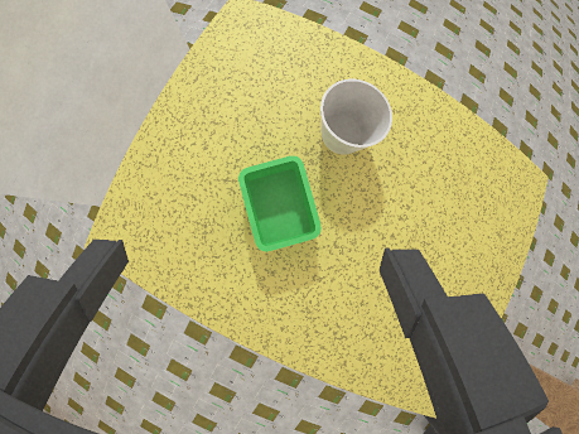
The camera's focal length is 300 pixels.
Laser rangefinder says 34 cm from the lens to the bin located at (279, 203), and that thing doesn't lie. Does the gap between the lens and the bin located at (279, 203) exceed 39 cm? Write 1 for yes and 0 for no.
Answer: 0
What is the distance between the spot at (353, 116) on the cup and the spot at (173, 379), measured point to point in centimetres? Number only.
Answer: 114.7
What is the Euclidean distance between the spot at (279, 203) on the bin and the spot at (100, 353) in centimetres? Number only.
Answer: 118.7
